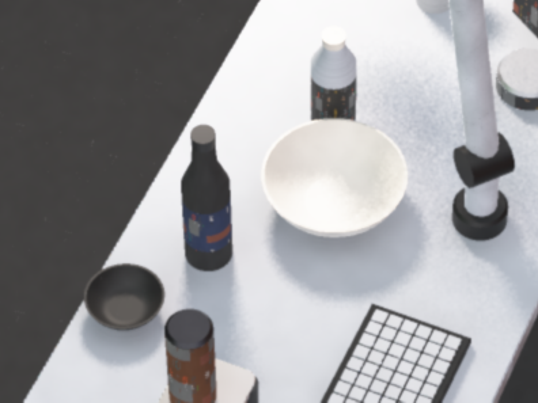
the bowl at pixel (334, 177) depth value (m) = 3.45
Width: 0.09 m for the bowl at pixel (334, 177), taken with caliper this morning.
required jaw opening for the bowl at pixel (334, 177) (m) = 0.09
